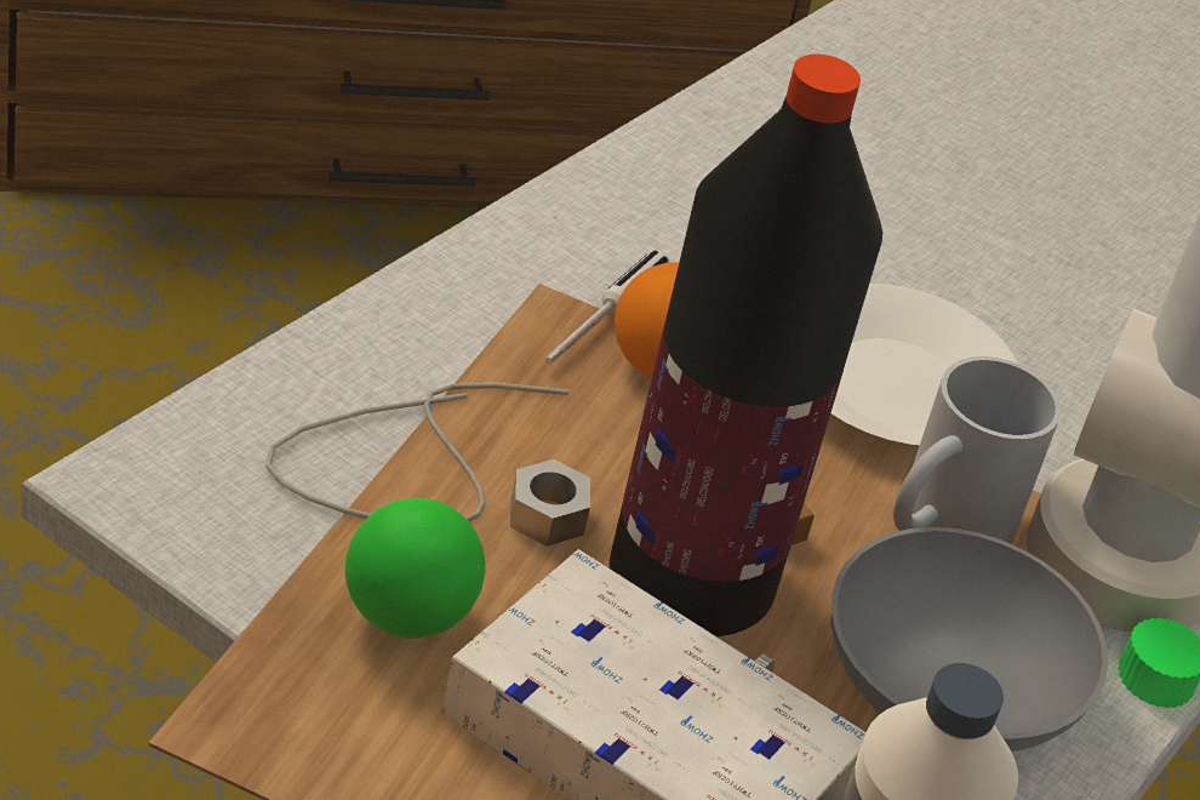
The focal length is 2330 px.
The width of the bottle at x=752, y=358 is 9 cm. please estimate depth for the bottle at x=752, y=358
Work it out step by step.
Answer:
Real size = 9.0 cm (given)
Edges: (667, 314), (844, 367)
Size in the image = √((844 − 667)² + (367 − 314)²) = 185 px
Depth = focal length × real size / size in the image = 2330 × 9.0 / 185 = 113.4 cm
